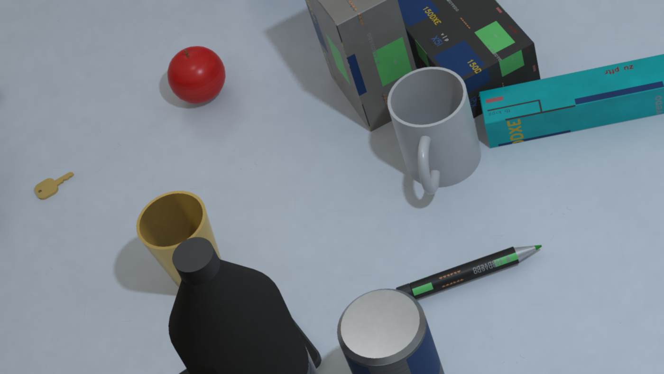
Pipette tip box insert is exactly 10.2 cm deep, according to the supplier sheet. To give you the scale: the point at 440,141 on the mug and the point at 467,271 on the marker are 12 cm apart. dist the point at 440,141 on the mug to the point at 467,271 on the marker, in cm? 12cm
